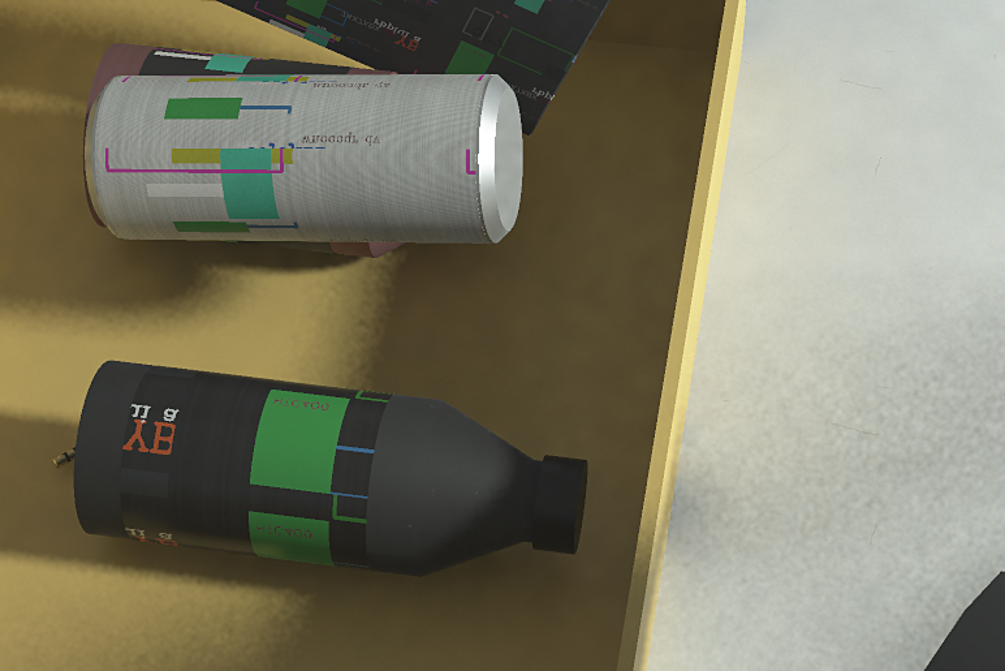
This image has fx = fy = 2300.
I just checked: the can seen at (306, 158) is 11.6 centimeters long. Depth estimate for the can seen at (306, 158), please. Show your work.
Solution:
Actual size ≈ 11.6 cm, as given
Endpoints: (85, 158), (522, 158)
Size in the image = 522 - 85 = 437 px
Depth = focal length × actual size / size in the image = 2300 × 11.6 / 437 = 61.1 cm
